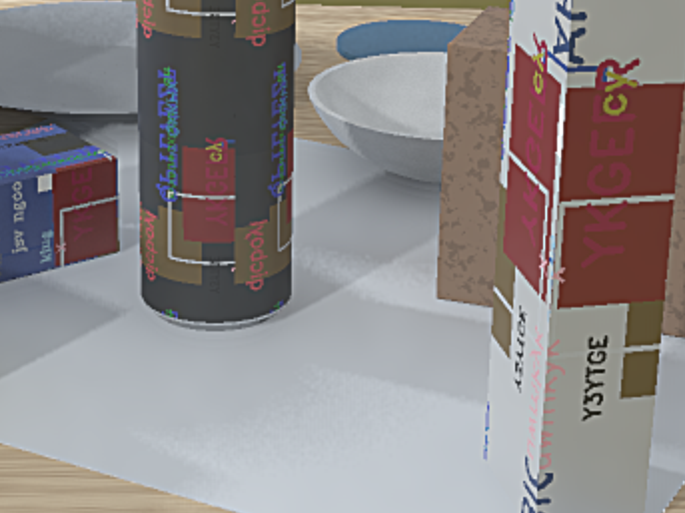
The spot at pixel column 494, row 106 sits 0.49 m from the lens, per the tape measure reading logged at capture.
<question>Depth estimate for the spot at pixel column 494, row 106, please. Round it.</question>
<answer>0.49 m</answer>
